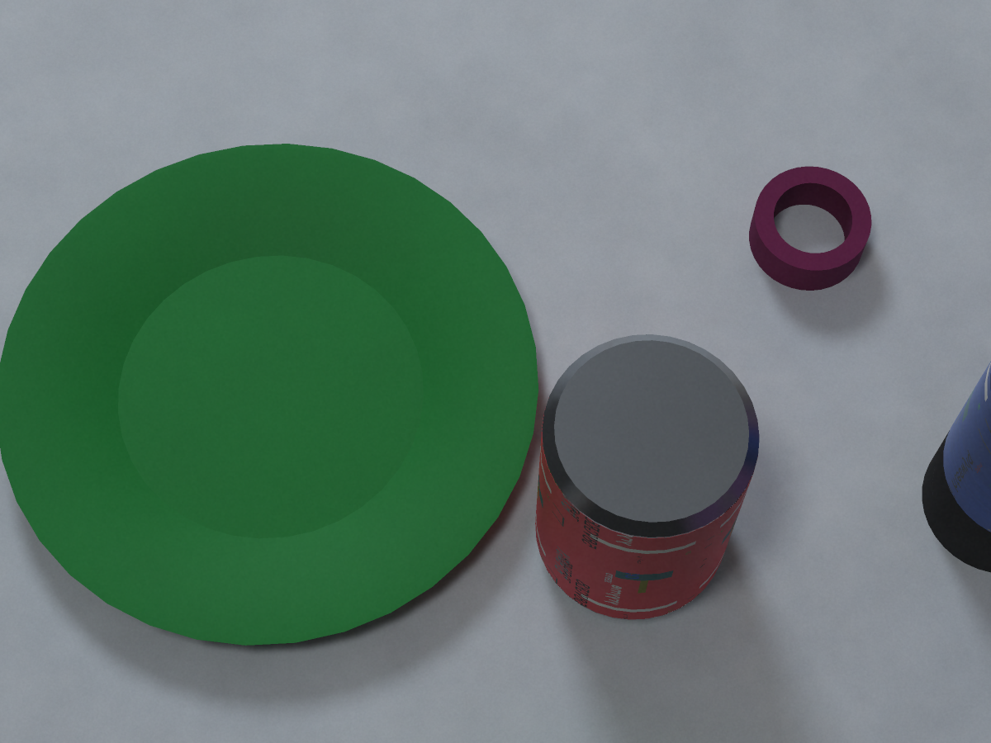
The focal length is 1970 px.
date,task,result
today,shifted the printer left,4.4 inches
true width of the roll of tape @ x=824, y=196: 1.8 inches
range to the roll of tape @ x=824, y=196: 32 inches
